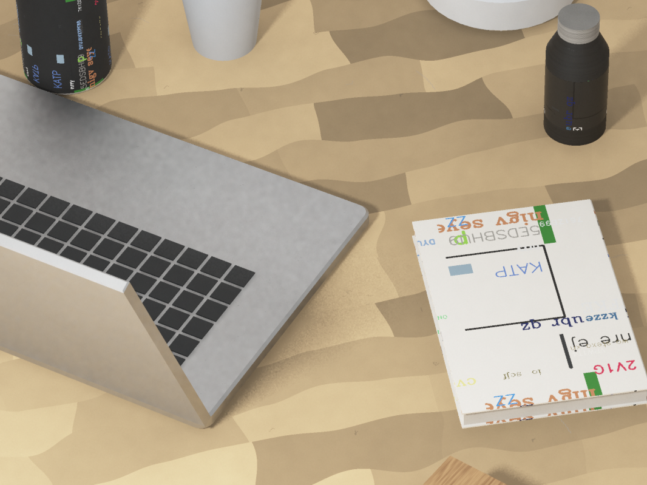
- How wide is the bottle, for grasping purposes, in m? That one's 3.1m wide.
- That 3.1m doesn't fit this picture. I'd estimate 0.05m.
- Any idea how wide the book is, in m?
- 0.13m.
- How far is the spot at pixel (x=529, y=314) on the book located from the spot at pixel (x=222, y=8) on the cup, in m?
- 0.36m.
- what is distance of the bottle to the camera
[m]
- 2.43m.
